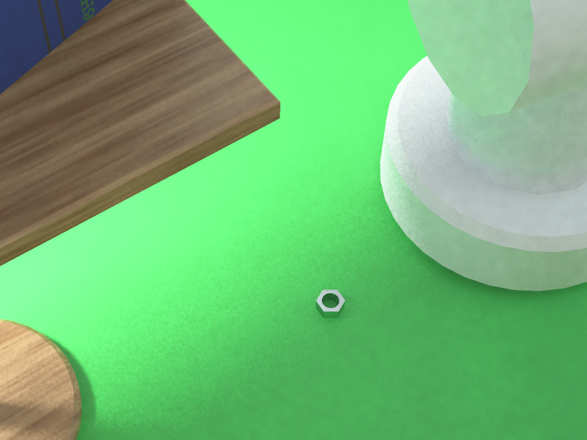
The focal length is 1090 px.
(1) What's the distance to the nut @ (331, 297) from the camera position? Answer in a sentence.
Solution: The nut @ (331, 297) is at a depth of 0.417 meters.
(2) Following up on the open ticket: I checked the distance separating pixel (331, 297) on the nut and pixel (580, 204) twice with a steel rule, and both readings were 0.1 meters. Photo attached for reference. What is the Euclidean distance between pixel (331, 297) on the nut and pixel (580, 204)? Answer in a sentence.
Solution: As the crow flies, pixel (331, 297) on the nut to pixel (580, 204) is 0.1 meters.
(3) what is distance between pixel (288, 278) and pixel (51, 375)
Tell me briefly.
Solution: Straight-line distance, pixel (288, 278) to pixel (51, 375): 0.099 meters.
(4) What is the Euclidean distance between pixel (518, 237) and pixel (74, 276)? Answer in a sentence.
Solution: Between pixel (518, 237) and pixel (74, 276), the distance is 0.171 meters.
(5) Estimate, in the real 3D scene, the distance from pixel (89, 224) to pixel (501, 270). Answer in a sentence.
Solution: The Euclidean distance from pixel (89, 224) to pixel (501, 270) measures 0.165 meters.
